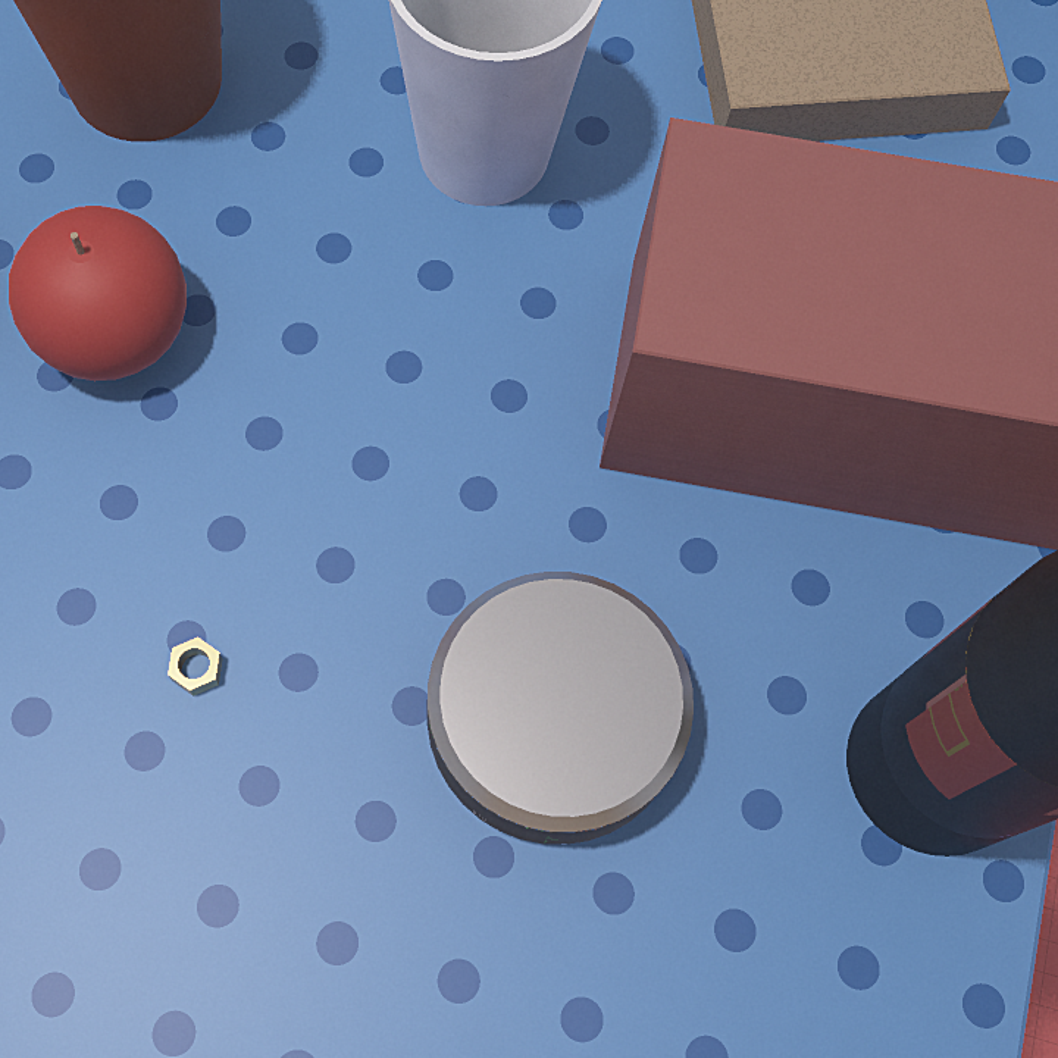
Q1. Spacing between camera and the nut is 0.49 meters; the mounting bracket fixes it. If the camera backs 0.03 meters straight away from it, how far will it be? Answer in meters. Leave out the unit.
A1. 0.52

